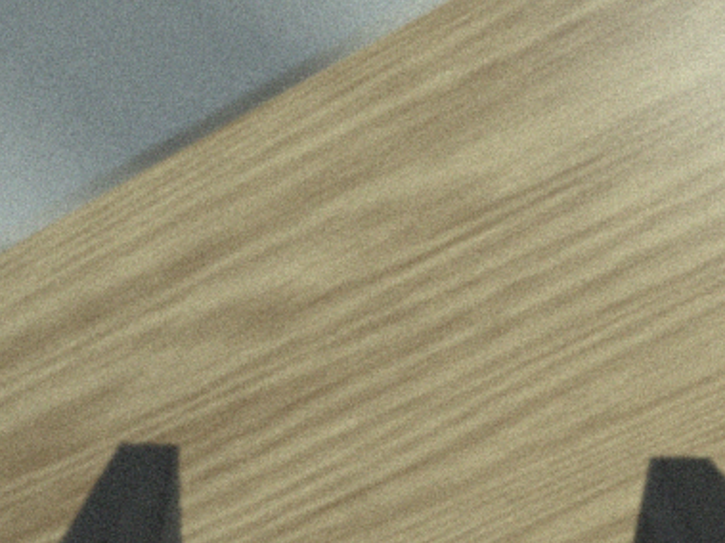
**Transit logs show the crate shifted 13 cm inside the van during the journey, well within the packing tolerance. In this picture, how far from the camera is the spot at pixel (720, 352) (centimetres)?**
About 84.8 cm.

